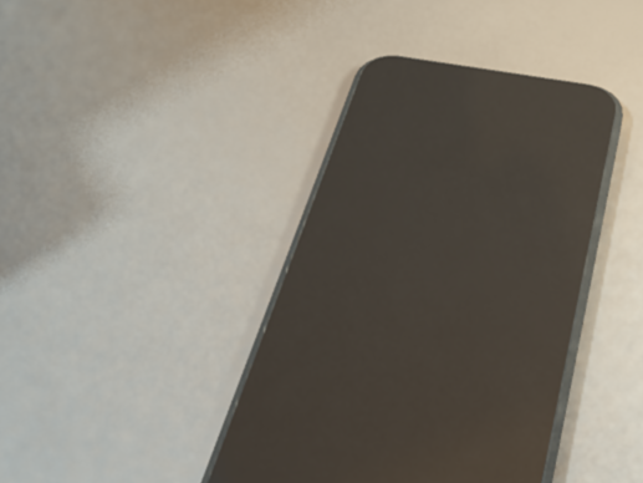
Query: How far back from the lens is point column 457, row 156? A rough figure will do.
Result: 33 cm.
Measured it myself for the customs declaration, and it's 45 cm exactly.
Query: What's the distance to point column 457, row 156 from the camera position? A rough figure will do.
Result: 45 cm.
